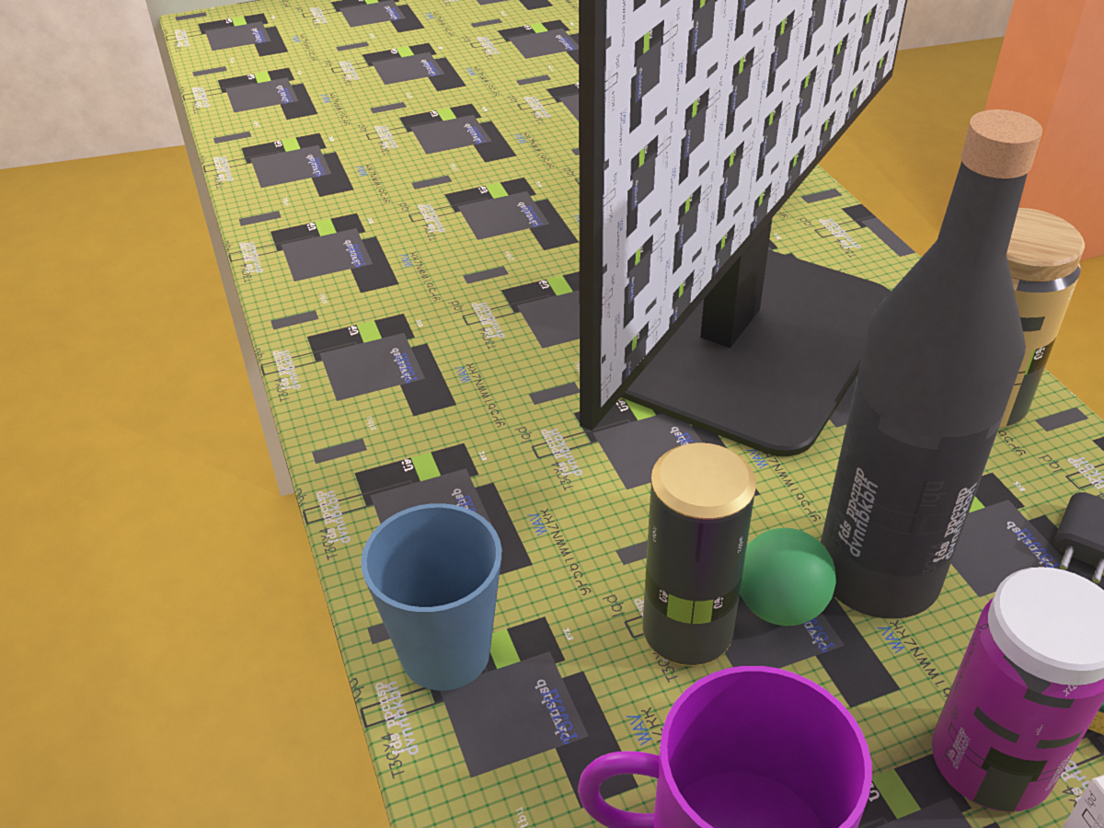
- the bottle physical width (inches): 2.9
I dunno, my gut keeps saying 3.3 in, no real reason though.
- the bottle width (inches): 2.9
